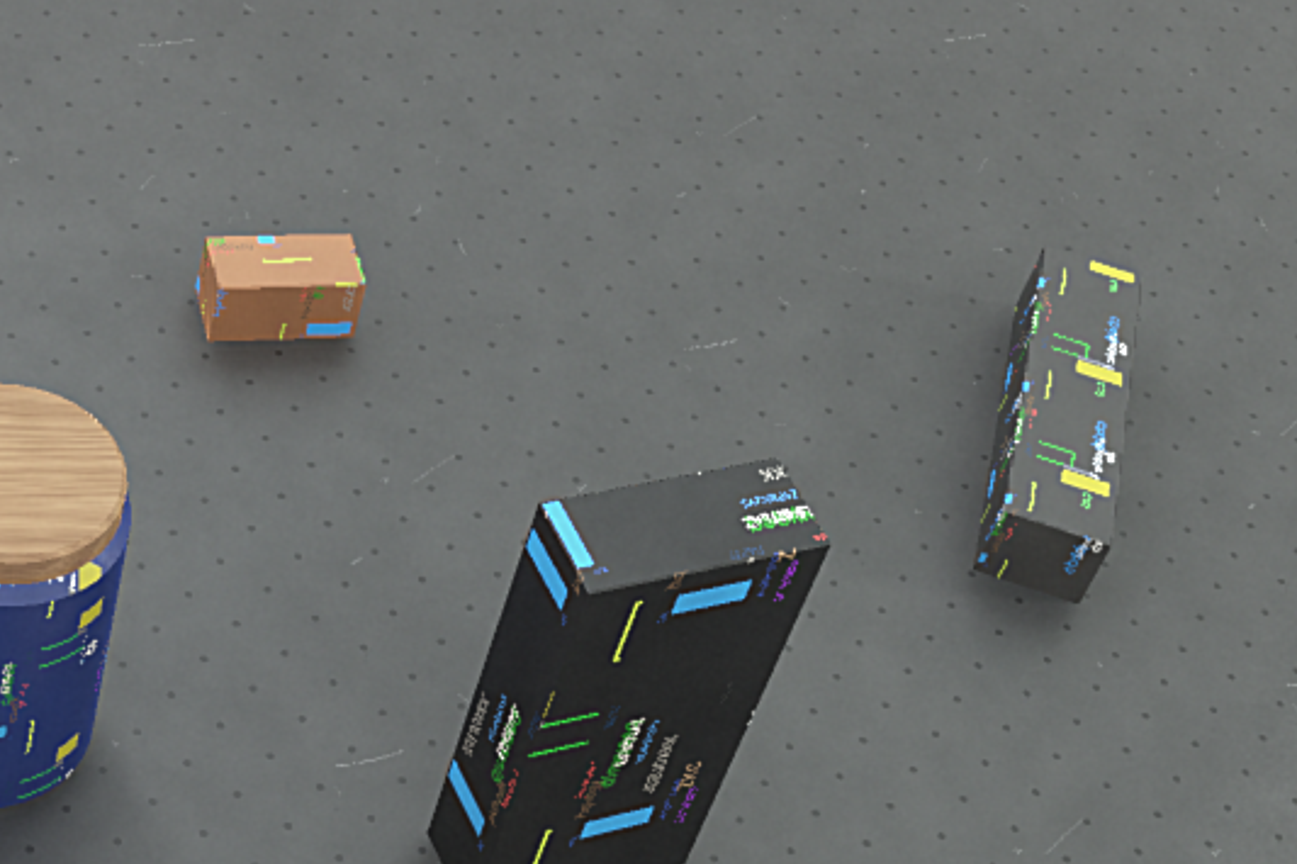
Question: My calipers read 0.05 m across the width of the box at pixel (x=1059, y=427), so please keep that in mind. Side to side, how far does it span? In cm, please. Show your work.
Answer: Real size ≈ 5.0 cm (given)
Answer: 5.0 cm
